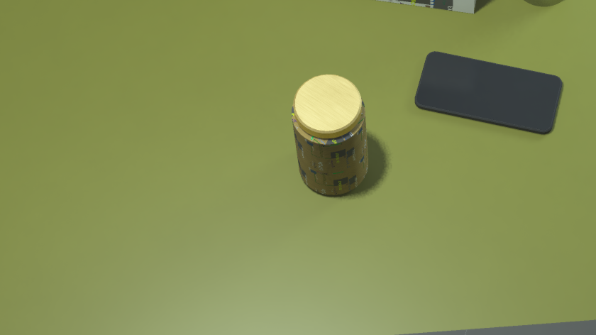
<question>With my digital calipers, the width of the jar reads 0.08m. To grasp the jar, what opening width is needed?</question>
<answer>0.08m</answer>
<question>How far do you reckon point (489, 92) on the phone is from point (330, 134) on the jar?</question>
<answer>0.26m</answer>
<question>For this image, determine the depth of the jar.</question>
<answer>1.75m</answer>
